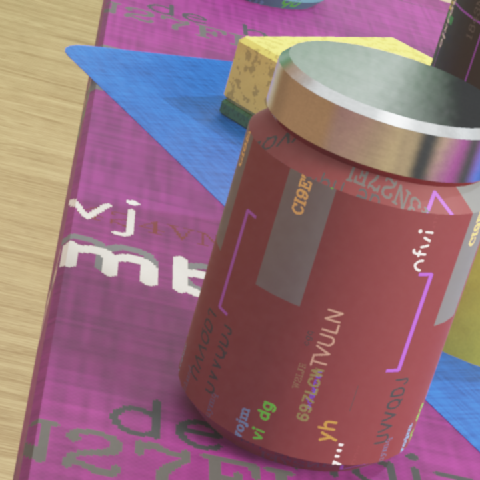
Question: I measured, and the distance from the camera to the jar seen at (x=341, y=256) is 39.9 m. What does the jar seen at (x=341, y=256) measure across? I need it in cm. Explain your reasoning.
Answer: 39.9 m can't be right, so I'll go by the picture.
Distance ≈ 39.9 cm
Edge pixels: (220, 219), (459, 299)
Size in the image = √((459 - 220)² + (299 - 219)²) = 252 px
Focal length ≈ 1630 px
Physical size = distance · size in the image / focal length = 39.9 · 252 / 1630 = 6.2 cm
